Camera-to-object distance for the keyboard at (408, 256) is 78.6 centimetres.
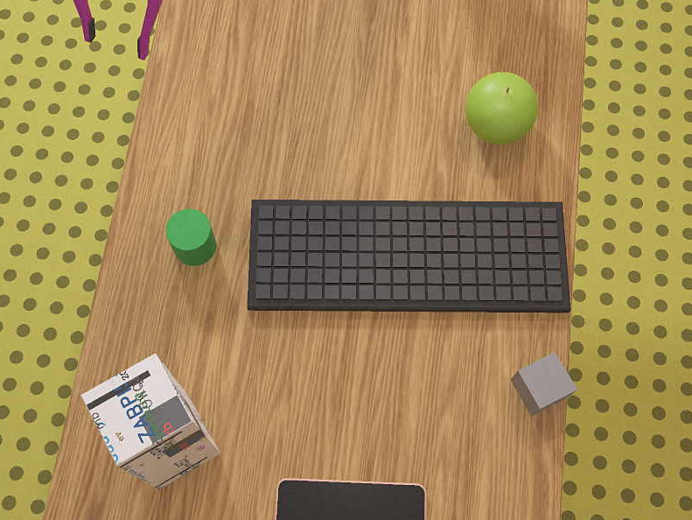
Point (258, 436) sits 74.6 centimetres from the camera.
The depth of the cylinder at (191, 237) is 76 centimetres.
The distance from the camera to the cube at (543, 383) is 72.7 centimetres.
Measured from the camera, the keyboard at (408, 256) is 78.6 centimetres away.
